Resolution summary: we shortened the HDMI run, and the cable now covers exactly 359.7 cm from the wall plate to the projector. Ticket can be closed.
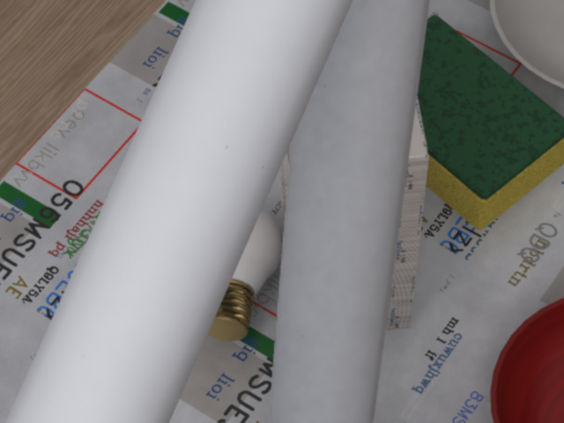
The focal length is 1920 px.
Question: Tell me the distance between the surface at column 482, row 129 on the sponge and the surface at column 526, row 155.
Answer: ~3.1 cm.

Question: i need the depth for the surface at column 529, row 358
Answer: ~104.8 cm.

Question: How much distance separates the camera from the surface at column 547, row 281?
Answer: ~110.1 cm.

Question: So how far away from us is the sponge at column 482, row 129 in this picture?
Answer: ~111.3 cm.

